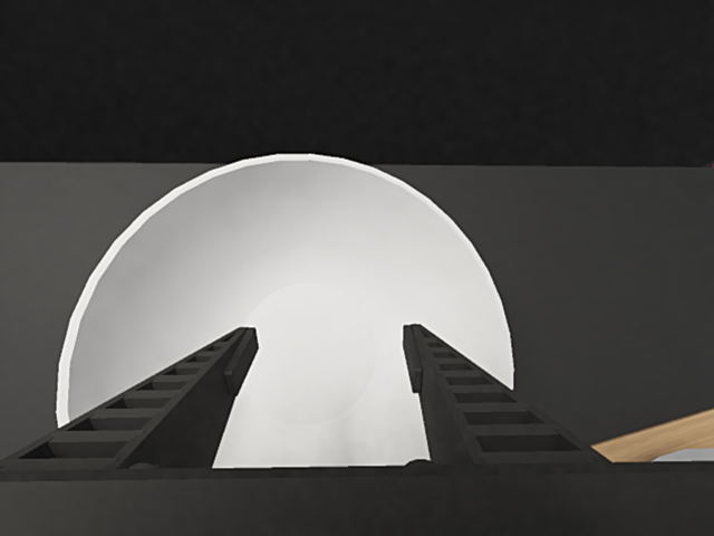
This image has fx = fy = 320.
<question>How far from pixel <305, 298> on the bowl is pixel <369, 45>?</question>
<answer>Straight line: 302 mm.</answer>
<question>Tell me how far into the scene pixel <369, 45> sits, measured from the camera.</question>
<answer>I'd estimate 343 mm.</answer>
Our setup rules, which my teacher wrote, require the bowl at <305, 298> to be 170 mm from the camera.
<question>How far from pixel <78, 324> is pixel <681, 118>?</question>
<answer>They're about 834 mm apart.</answer>
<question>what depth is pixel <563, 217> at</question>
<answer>About 245 mm from the camera.</answer>
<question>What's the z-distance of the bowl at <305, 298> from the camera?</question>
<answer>183 mm or so.</answer>
